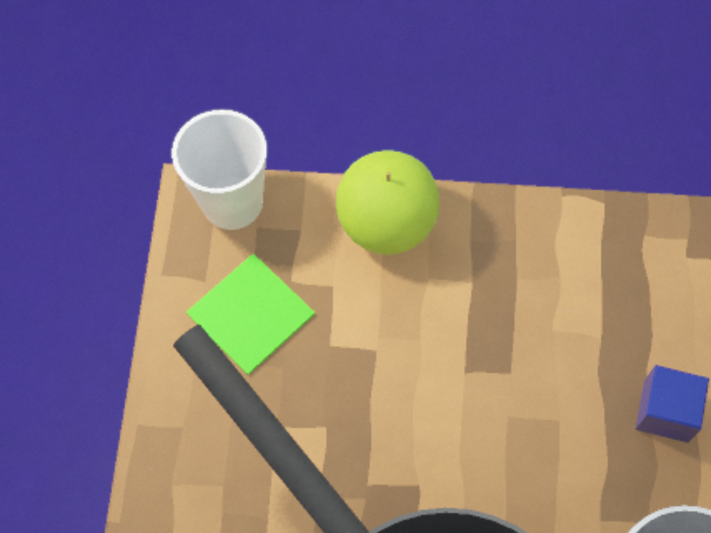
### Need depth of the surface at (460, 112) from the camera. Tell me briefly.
The camera is 191.6 cm from the surface at (460, 112).

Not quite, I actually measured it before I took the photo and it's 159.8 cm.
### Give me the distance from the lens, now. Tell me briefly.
You said it's 159.8 cm.

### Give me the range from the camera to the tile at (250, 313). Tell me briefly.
70.5 cm from the camera.

